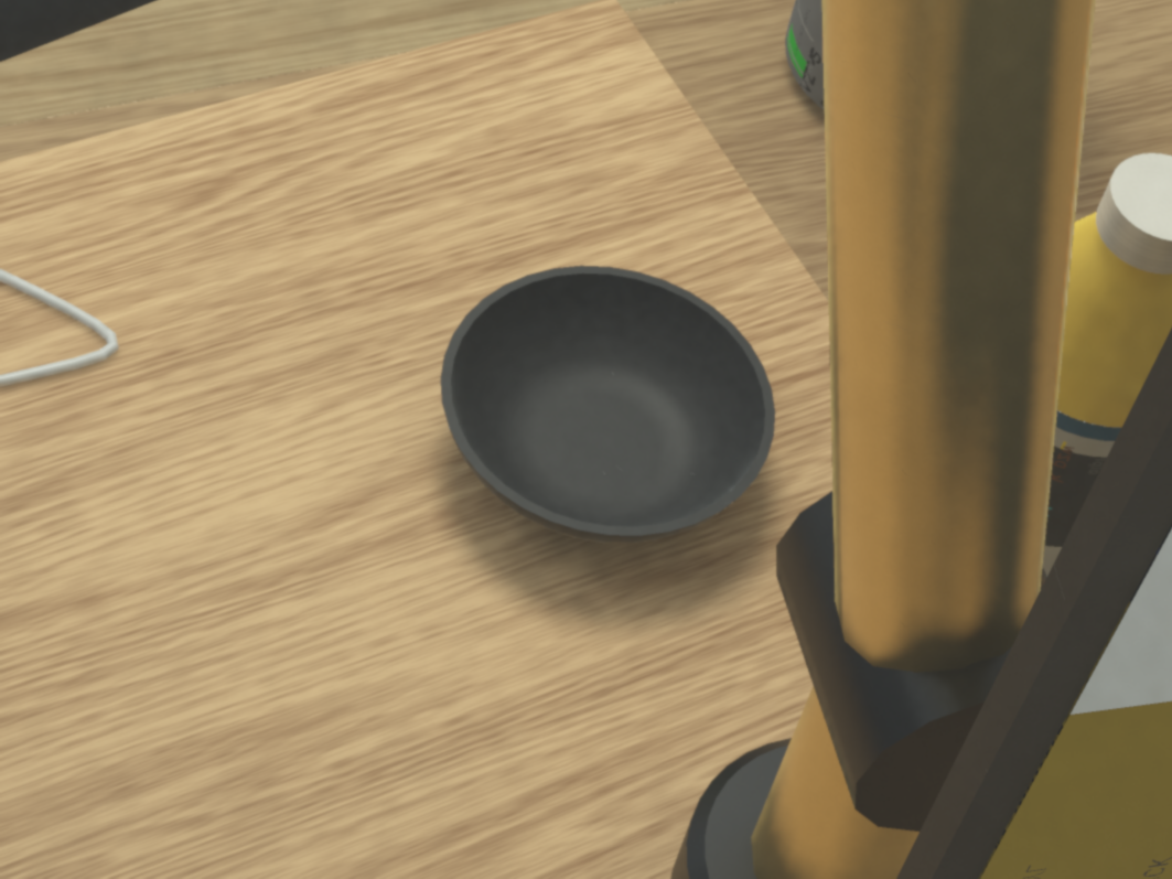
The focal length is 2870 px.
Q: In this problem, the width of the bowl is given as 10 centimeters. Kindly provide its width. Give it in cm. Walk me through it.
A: Actual size ~ 10.0 cm (given)
Answer: 10.0 cm
